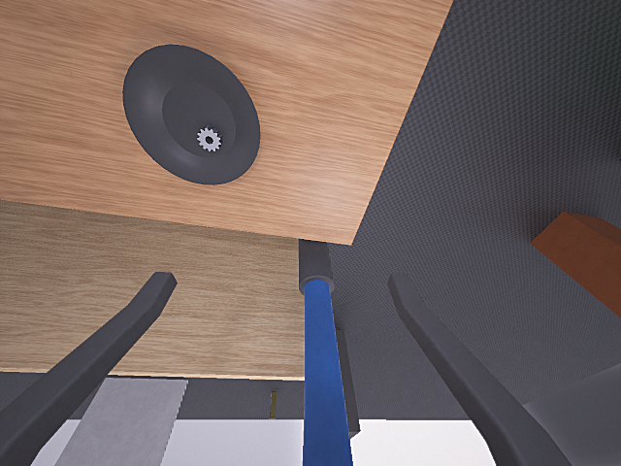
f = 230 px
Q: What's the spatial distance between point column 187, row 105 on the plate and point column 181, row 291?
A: 545 mm
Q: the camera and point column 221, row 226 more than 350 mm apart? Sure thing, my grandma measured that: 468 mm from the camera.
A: Yep
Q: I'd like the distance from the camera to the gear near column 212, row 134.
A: 342 mm
